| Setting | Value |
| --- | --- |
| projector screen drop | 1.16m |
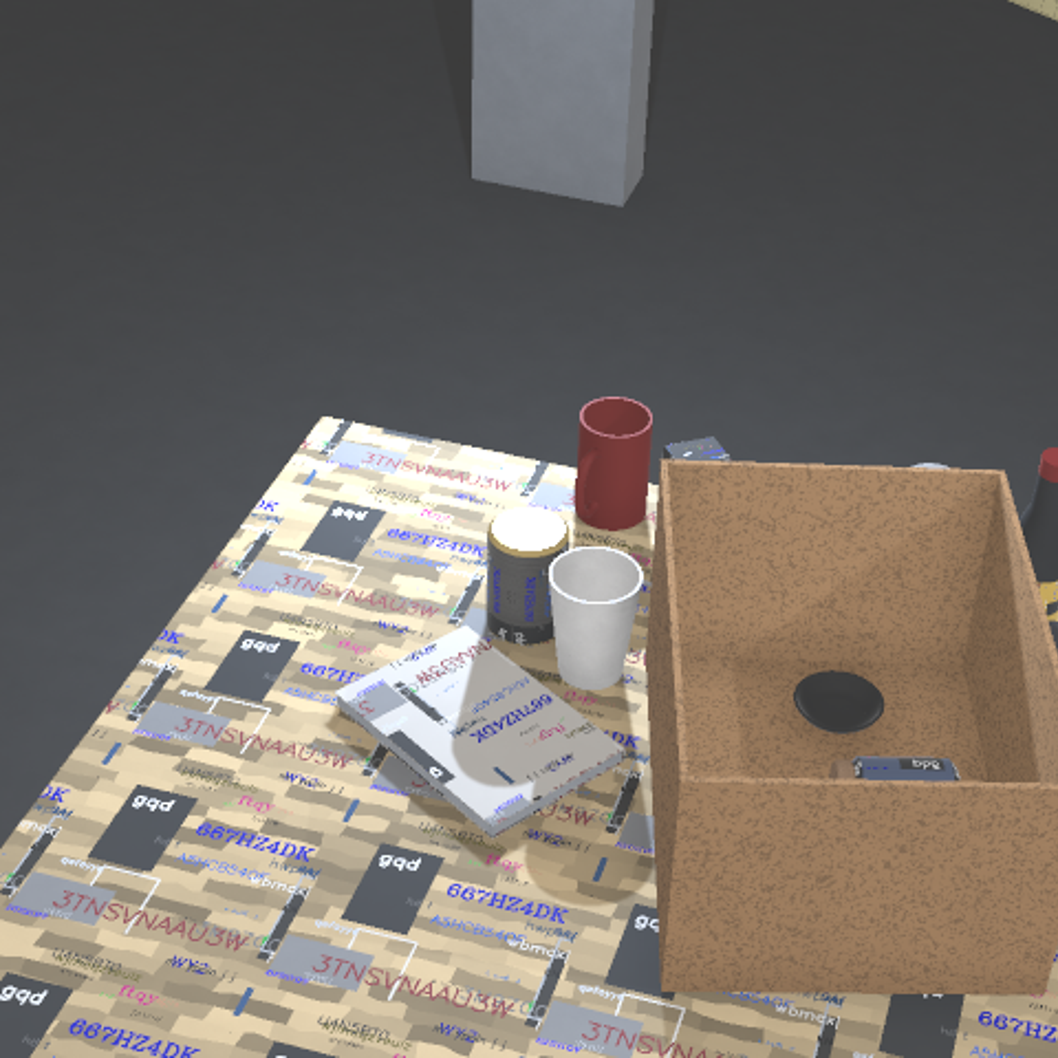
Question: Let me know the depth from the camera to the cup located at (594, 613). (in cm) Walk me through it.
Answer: Real span: about 6.9 cm
Edges: (554, 618), (633, 618)
Span in pixels = 633 - 554 = 79 px
Focal length: about 2110 px
Depth = focal length * real span / span in pixels = 2110 * 6.9 / 79 = 184.3 cm
